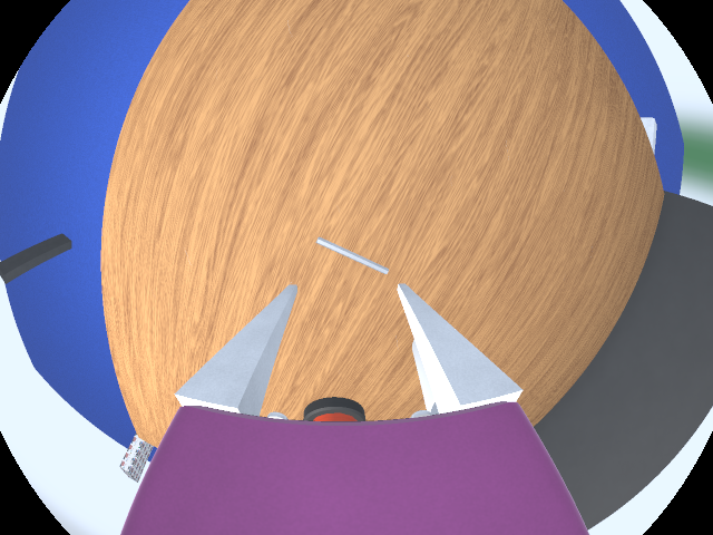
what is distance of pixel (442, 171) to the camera 20.8 centimetres
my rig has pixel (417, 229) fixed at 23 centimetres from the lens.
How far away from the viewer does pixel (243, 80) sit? 16.1 centimetres
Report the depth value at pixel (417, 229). 23 centimetres
